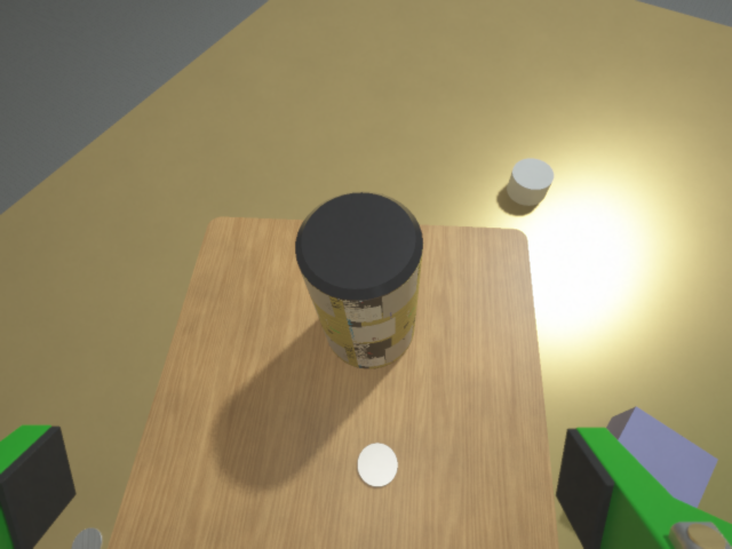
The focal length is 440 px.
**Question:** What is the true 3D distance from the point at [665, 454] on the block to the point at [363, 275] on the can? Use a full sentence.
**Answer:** The distance from the point at [665, 454] on the block to the point at [363, 275] on the can is 20 cm.

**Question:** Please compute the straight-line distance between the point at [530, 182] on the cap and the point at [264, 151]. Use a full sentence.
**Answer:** The direct distance between the point at [530, 182] on the cap and the point at [264, 151] works out to 24.2 cm.

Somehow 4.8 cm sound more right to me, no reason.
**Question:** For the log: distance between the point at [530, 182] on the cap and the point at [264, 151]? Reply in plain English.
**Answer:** Straight-line distance, the point at [530, 182] on the cap to the point at [264, 151]: 24.2 cm.

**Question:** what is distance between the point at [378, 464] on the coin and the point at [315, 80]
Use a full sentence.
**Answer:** The distance from the point at [378, 464] on the coin to the point at [315, 80] is 38 cm.

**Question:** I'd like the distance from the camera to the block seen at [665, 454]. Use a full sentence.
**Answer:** Measured from the camera, the block seen at [665, 454] is 24.8 cm away.

